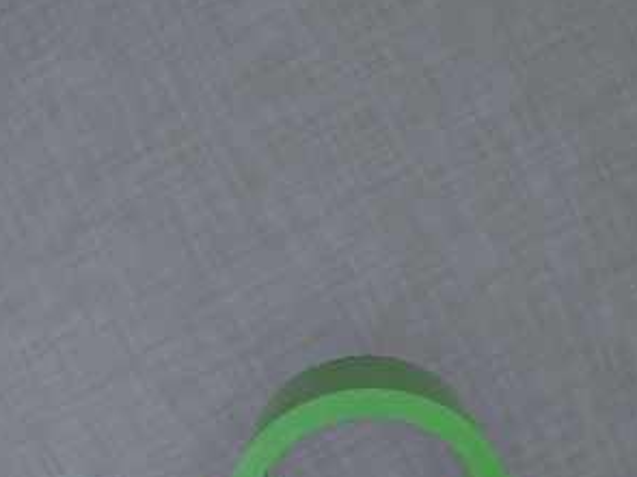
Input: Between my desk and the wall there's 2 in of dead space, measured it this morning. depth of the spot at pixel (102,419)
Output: 10.5 in
